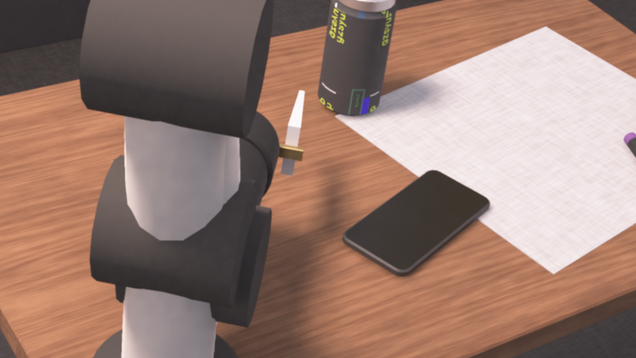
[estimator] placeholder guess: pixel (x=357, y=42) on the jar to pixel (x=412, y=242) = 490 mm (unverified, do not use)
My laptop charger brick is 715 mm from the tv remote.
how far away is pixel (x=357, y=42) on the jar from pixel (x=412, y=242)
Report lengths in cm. Around 22.8 centimeters, point to point.
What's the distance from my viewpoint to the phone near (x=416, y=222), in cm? The depth is 115.2 centimeters.
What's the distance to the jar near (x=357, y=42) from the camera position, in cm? That's 123.3 centimeters.
